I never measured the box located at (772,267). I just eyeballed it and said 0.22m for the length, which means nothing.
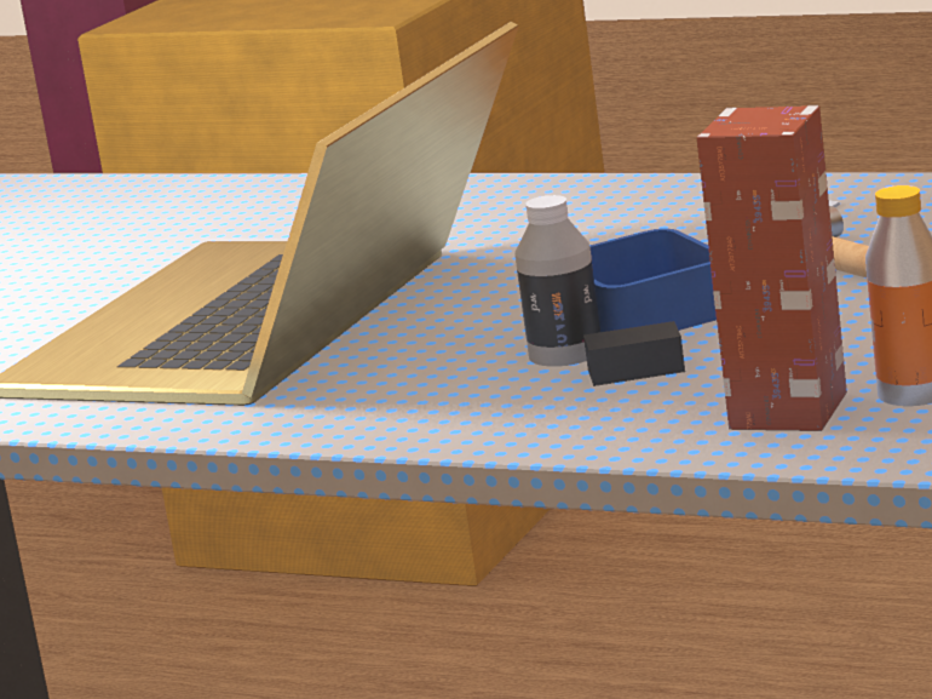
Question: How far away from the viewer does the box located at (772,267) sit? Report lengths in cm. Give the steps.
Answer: Actual size ≈ 21.6 cm
Edges: (756, 107), (787, 431)
Size in the image = √((787 − 756)² + (431 − 107)²) = 325 px
Focal length ≈ 2540 px
Distance = focal length × actual size ÷ size in the image = 2540 × 21.6 ÷ 325 = 168.8 cm
